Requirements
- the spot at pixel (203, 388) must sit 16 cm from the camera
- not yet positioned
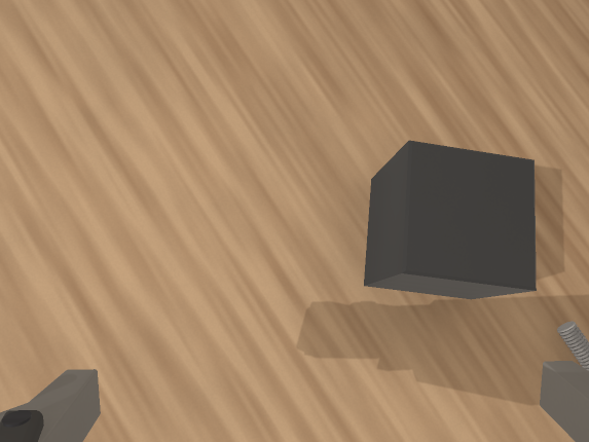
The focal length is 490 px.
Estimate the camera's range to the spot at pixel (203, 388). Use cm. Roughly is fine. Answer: 18
